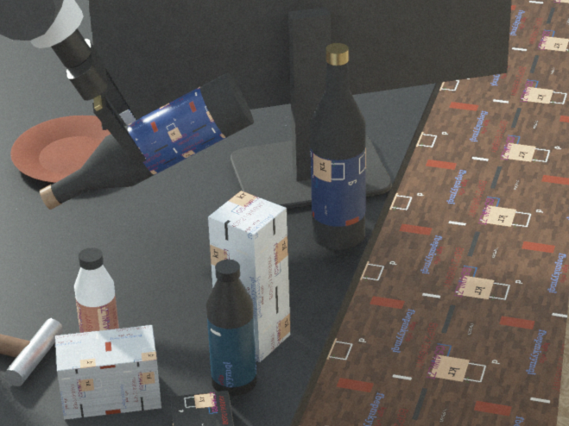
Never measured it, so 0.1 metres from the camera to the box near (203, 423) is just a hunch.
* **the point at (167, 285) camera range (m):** 2.23
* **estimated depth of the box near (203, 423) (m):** 1.95
